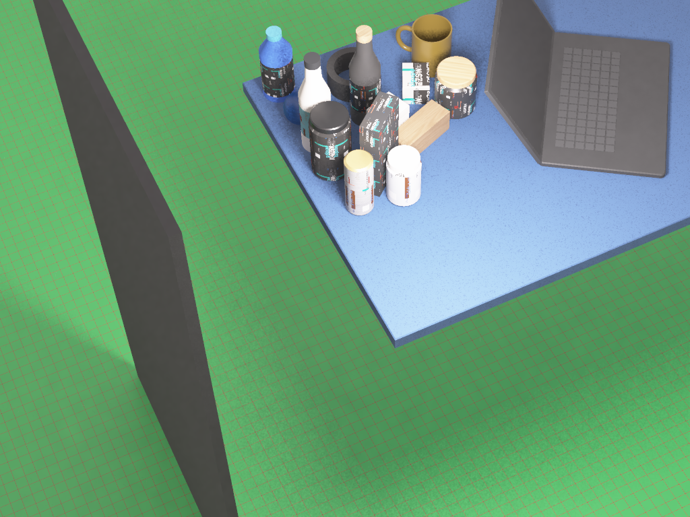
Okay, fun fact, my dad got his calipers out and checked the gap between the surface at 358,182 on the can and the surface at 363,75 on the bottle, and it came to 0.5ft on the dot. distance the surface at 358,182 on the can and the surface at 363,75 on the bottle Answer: 0.5ft
